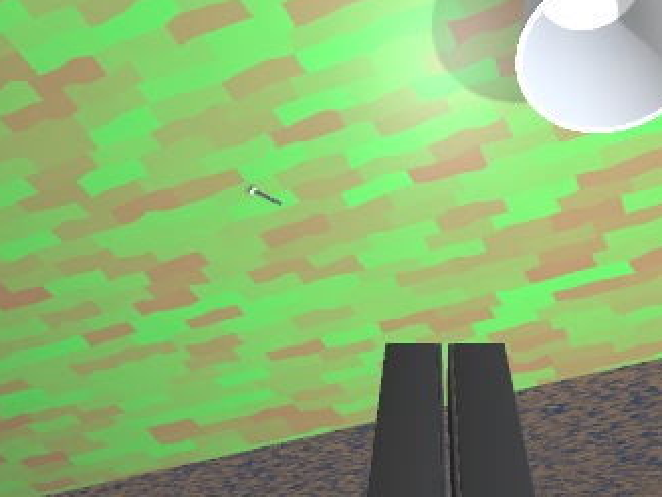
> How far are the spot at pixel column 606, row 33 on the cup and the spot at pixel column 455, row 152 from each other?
125 millimeters
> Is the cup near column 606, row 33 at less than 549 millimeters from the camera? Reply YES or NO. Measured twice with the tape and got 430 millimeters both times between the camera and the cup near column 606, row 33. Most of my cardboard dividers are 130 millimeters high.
YES
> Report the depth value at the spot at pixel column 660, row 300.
593 millimeters
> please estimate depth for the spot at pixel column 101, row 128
526 millimeters
